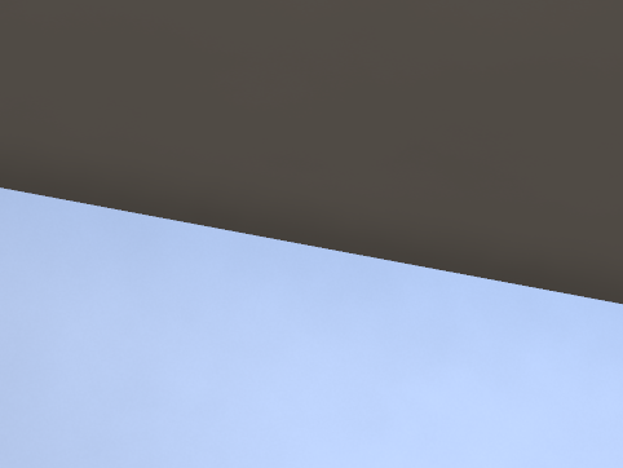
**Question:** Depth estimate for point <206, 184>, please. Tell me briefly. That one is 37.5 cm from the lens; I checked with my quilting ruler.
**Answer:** Point <206, 184> has a depth from the camera of 37.5 cm.

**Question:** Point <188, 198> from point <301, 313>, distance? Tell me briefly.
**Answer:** From point <188, 198> to point <301, 313> it is 3.9 cm.

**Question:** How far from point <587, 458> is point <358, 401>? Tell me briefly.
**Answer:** A string stretched from point <358, 401> to point <587, 458> would measure 5.8 cm.

